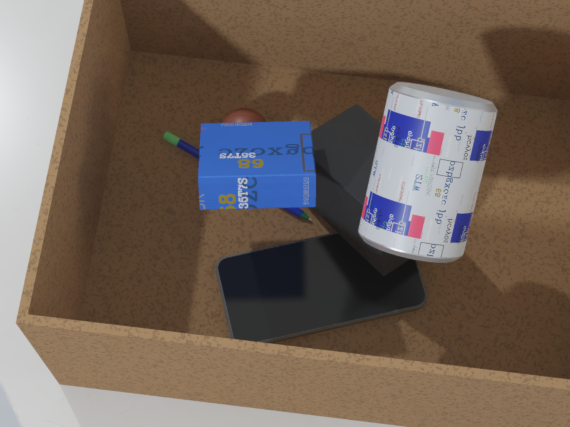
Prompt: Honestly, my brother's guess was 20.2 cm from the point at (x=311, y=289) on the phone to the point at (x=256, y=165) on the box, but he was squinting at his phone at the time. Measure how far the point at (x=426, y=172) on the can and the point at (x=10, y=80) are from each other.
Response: A string stretched from the point at (x=426, y=172) on the can to the point at (x=10, y=80) would measure 40.9 cm.

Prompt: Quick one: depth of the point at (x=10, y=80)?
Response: In camera coordinates, the point at (x=10, y=80) has a depth of 99.7 cm.

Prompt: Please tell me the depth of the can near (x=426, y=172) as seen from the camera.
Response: The z-distance from the camera to the can near (x=426, y=172) is 76.5 cm.

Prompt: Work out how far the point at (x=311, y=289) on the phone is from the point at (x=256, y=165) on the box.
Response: A string stretched from the point at (x=311, y=289) on the phone to the point at (x=256, y=165) on the box would measure 14.1 cm.

